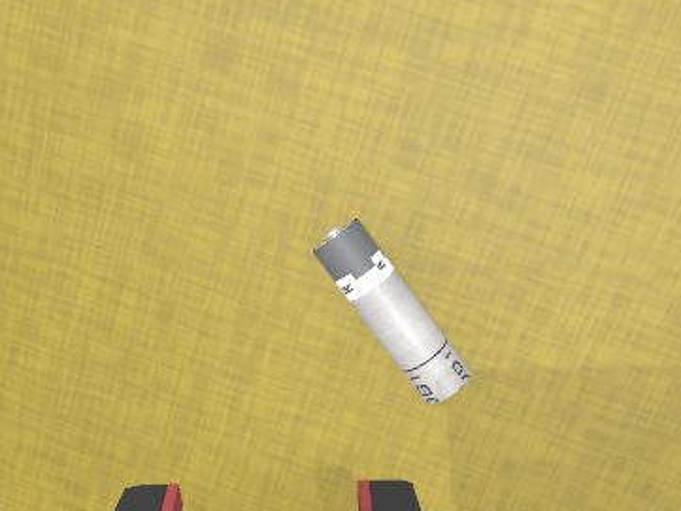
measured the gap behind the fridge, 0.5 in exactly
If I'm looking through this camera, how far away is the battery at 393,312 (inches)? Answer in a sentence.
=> I'd estimate 6 in.
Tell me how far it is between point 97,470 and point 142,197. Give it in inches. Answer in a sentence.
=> The distance is about 3.4 in.
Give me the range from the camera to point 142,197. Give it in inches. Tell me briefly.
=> 6.6 in or so.
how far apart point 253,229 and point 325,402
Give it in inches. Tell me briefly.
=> Just about 2.1 in.
